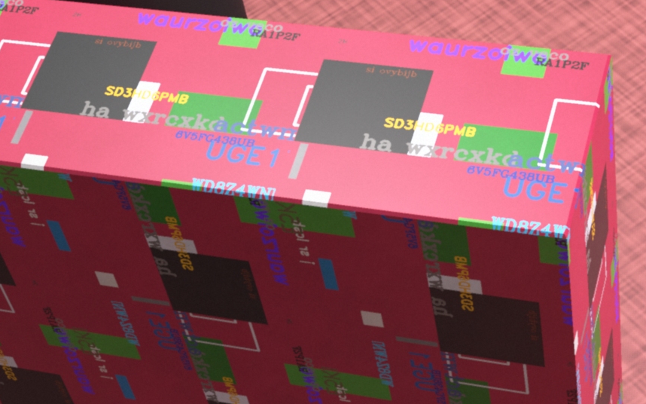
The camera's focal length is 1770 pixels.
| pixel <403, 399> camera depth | 0.485m |
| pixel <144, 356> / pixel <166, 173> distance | 0.088m |
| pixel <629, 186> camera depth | 0.802m |
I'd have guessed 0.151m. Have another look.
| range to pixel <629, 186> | 0.802m |
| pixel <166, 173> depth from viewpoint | 0.436m |
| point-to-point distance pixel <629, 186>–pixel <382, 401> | 0.342m |
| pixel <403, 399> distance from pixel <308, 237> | 0.072m |
